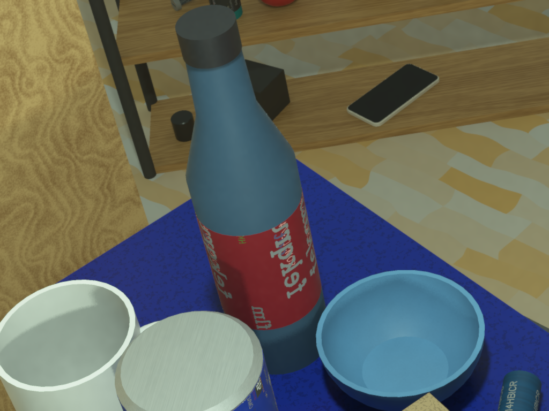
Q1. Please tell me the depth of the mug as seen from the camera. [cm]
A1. 71cm

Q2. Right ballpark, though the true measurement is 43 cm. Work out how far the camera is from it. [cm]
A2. 43cm

